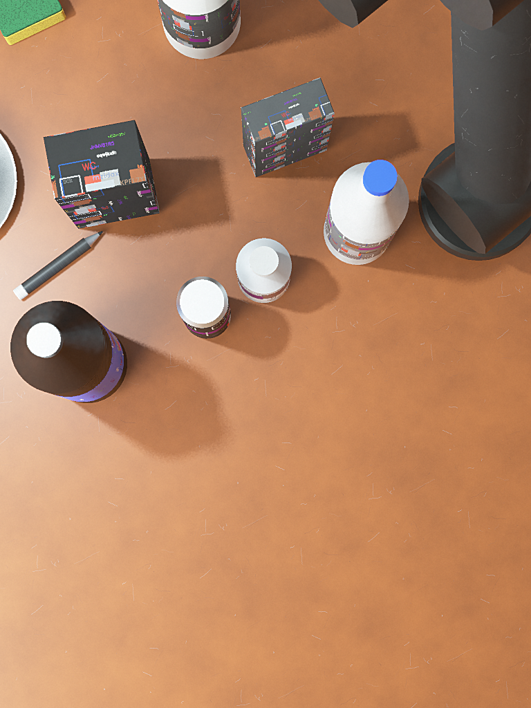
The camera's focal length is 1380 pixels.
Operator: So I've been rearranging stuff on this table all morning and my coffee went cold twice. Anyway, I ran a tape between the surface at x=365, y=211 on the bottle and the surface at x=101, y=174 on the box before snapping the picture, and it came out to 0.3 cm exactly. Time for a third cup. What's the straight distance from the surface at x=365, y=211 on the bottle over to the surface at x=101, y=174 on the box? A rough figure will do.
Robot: Roughly 0.3 metres. The 0.3 cm figure must have the wrong number or unit.
